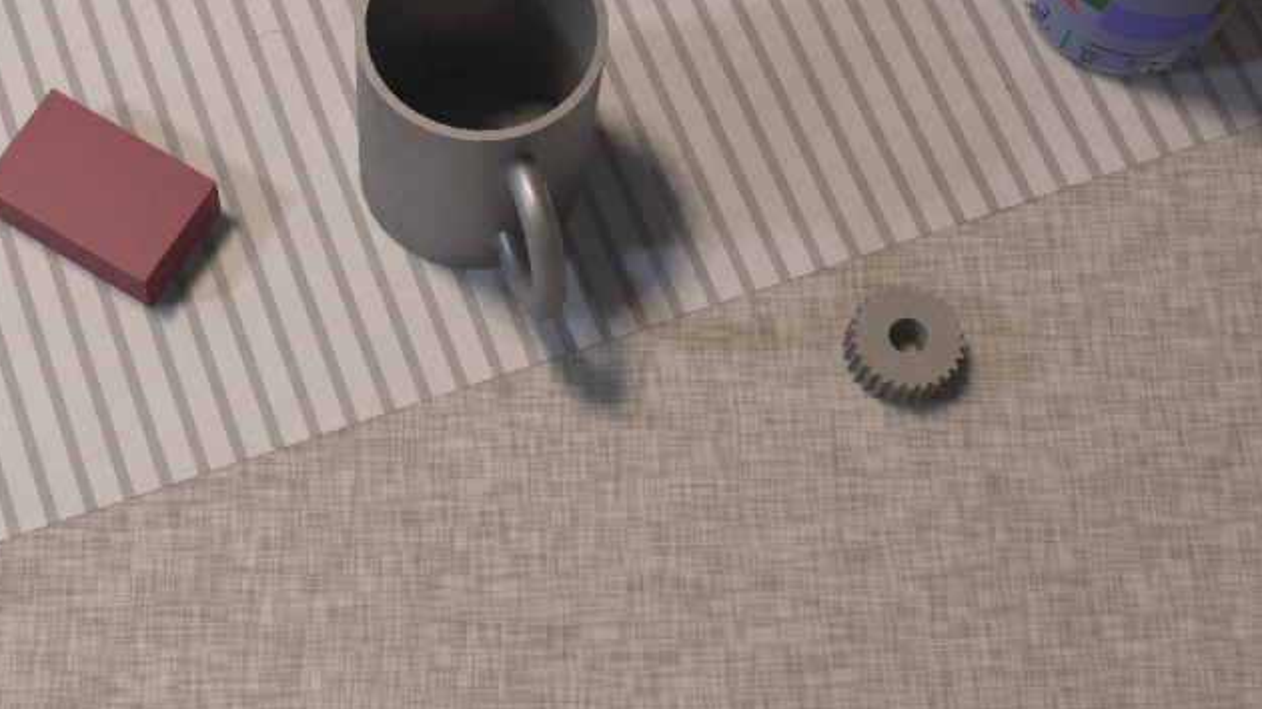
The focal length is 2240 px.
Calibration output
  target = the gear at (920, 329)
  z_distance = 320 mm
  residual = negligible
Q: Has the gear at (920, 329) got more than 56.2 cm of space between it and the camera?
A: No.
